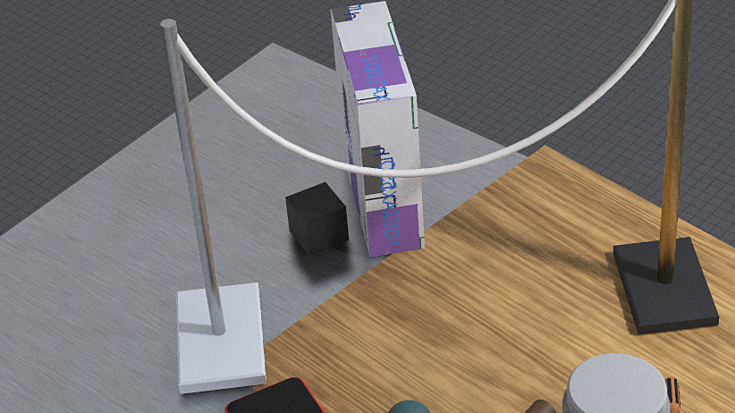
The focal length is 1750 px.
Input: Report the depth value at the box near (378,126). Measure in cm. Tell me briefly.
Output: Estimated at 162 centimeters.
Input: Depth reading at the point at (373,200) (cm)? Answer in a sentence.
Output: Its depth is about 168 centimeters.
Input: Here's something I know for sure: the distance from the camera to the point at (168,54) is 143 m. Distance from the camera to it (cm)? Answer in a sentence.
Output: Roughly 143 centimeters. The 143 m figure must have the wrong number or unit.
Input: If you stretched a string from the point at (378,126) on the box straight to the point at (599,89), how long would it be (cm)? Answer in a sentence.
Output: The distance is about 23 centimeters.
